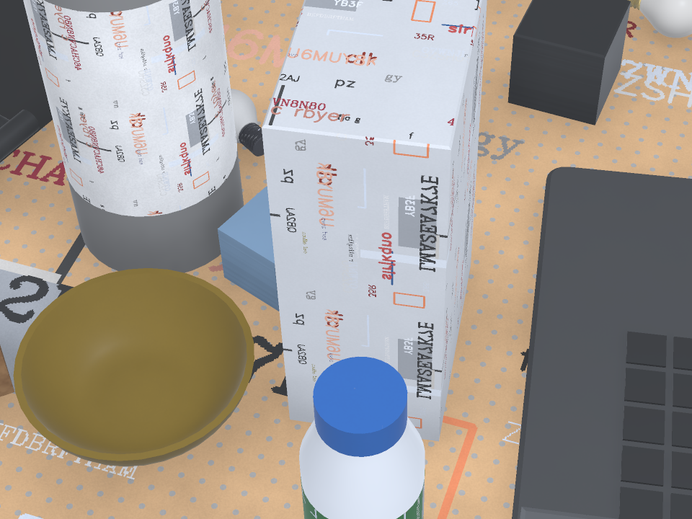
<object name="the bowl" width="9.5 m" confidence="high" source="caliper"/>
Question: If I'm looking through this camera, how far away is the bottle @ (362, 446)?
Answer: Somewhere near 44.7 cm.

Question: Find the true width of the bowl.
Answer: 9.5 m can't be right. It looks like about 9.5 cm.

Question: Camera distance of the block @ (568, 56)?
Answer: It's 66.7 cm away.

